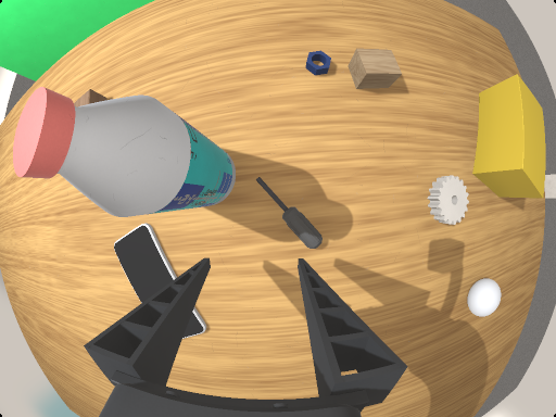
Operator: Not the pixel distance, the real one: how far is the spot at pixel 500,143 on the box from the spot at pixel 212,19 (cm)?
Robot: 41.7
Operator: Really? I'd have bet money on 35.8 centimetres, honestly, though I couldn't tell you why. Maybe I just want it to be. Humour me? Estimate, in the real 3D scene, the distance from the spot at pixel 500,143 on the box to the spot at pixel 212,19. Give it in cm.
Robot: 41.7
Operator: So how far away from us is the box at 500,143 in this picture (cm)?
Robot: 15.8
